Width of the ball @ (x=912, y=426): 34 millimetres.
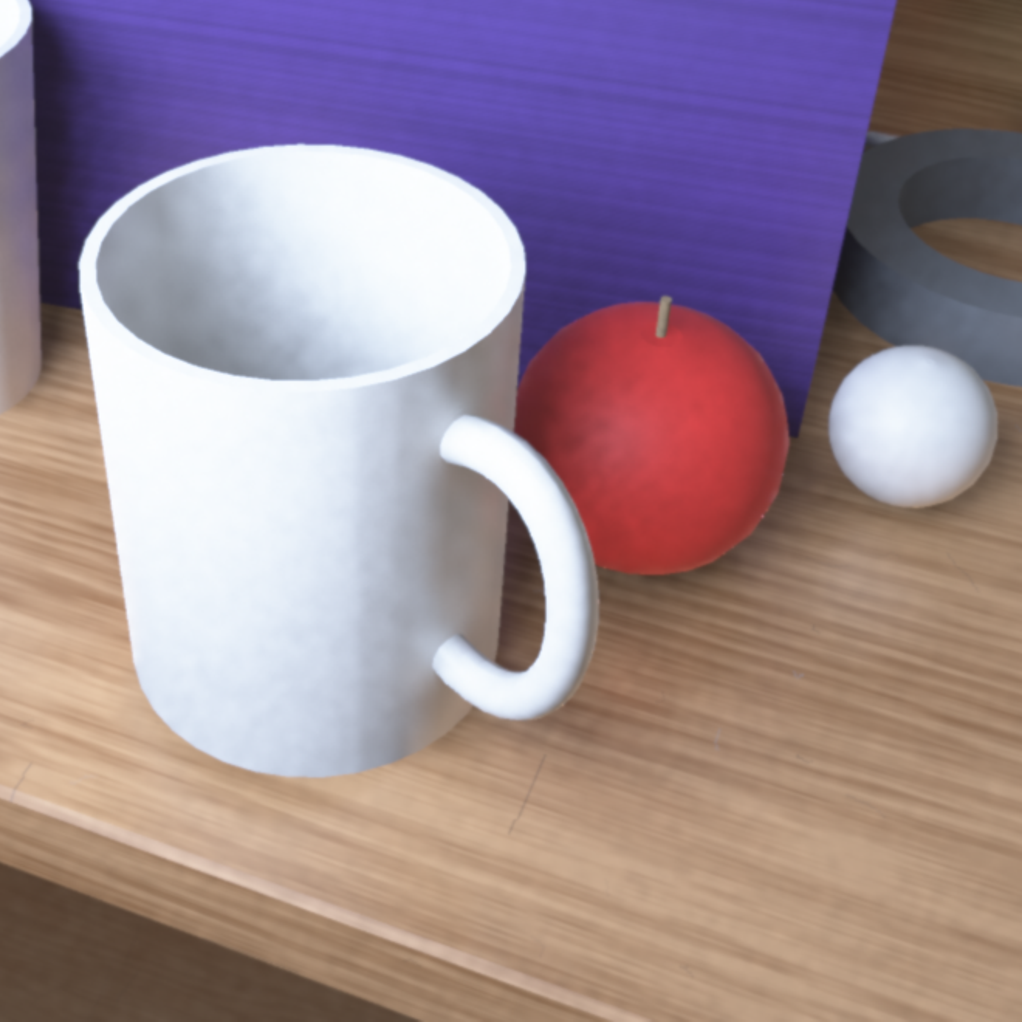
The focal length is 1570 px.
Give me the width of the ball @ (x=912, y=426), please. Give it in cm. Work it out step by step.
True size: about 3.4 cm (as stated)
So the width is 3.4 cm.
